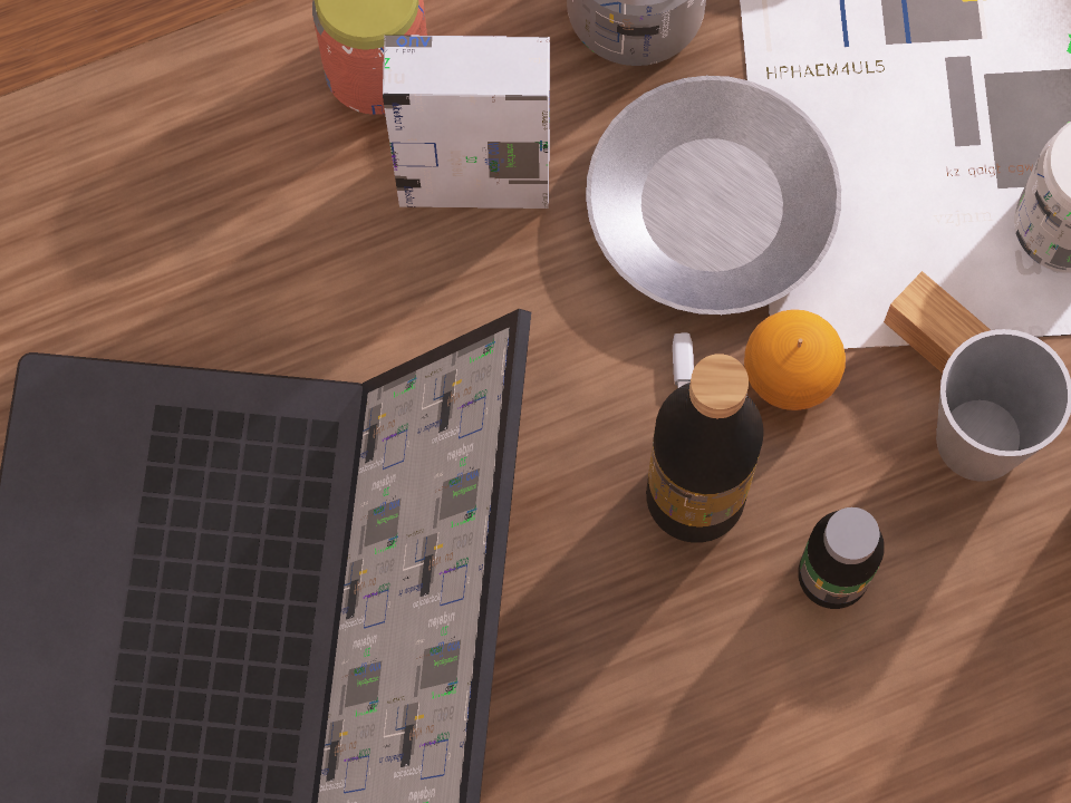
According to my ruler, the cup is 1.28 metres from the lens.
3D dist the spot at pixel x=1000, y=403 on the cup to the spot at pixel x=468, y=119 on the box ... 0.3 metres.
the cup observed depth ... 1.28 metres.
